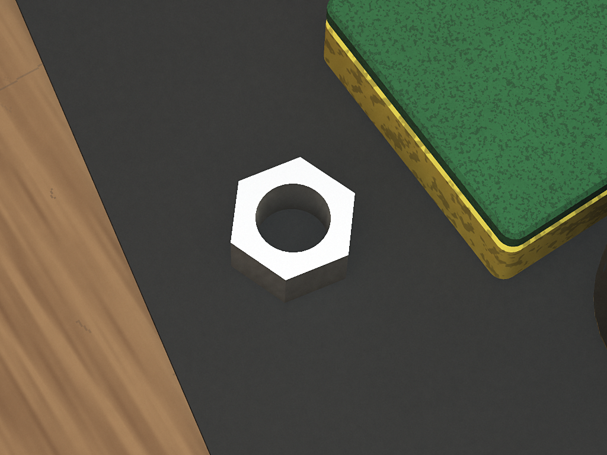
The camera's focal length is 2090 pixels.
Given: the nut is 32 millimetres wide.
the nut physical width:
32 millimetres
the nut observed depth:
582 millimetres
